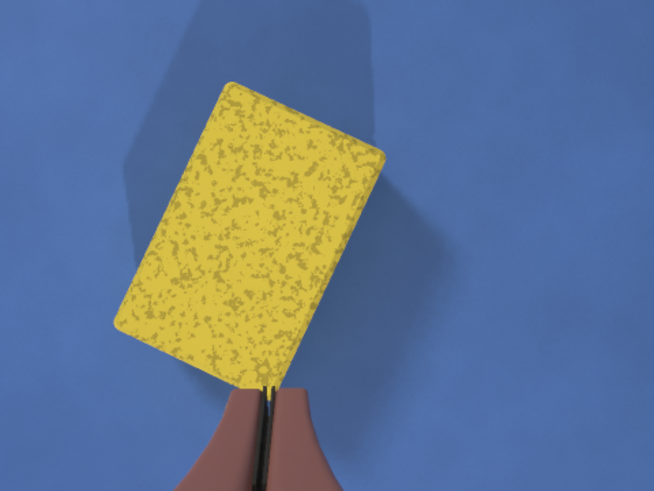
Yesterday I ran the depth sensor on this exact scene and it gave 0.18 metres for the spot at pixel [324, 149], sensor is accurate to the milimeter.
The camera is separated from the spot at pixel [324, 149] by 0.18 metres.
